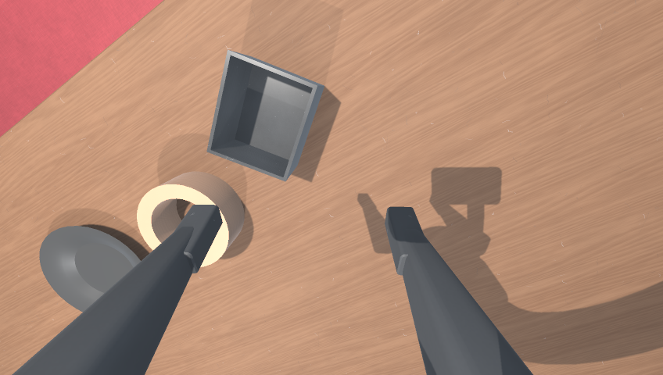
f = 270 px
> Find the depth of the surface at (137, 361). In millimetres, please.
64
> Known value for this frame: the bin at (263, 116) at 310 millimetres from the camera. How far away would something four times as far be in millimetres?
1240
